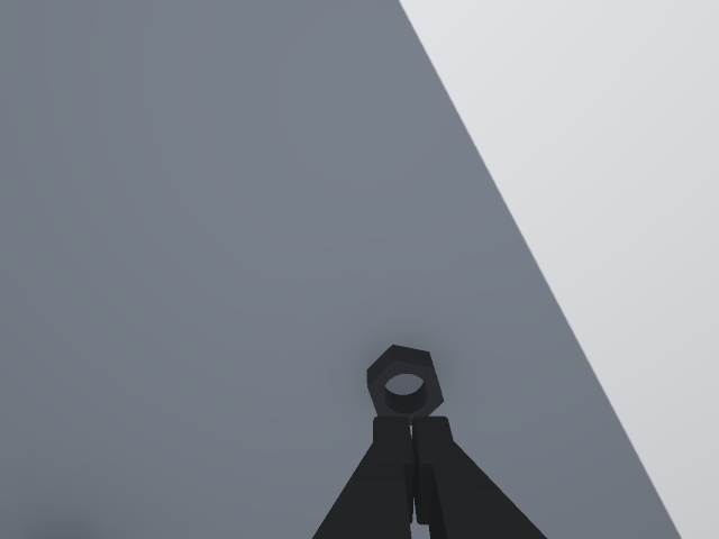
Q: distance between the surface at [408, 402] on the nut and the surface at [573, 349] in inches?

As the crow flies, the surface at [408, 402] on the nut to the surface at [573, 349] is 2in.

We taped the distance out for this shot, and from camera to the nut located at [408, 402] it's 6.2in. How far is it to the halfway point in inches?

It works out to 3.1in.

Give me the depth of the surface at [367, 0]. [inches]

The depth of the surface at [367, 0] is 5.1in.

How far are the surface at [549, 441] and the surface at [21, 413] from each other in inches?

Between the surface at [549, 441] and the surface at [21, 413], the distance is 6.4in.

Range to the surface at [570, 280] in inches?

The camera is separated from the surface at [570, 280] by 5.9in.

